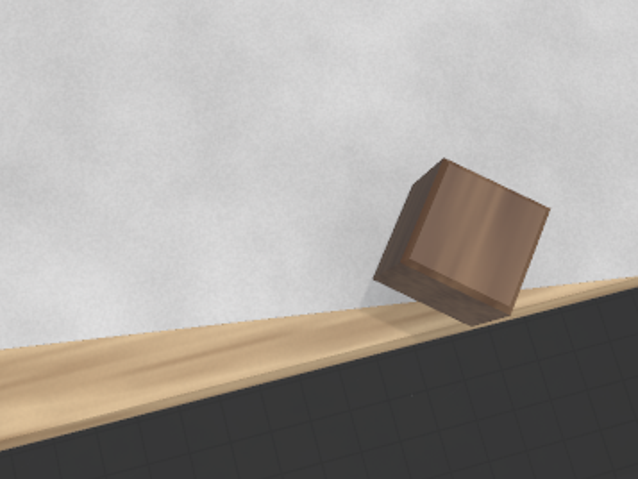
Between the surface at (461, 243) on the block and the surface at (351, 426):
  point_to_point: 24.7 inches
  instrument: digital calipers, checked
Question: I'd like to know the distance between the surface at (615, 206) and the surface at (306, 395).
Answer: ~23.4 inches

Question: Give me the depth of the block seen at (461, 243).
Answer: ~6.5 inches

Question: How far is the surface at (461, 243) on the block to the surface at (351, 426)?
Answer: 24.7 inches

